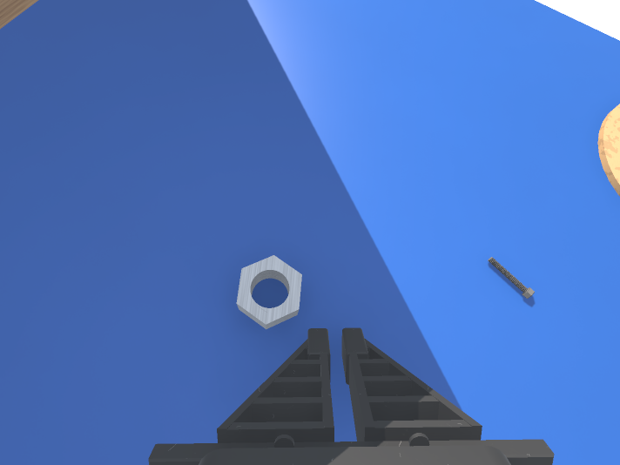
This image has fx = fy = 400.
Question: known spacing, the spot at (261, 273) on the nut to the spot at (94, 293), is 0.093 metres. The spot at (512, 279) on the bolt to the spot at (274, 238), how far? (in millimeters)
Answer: 146

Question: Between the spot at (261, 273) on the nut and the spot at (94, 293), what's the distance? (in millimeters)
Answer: 93

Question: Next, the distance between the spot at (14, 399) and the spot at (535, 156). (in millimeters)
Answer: 345

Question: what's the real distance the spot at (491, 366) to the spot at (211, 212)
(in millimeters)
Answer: 186

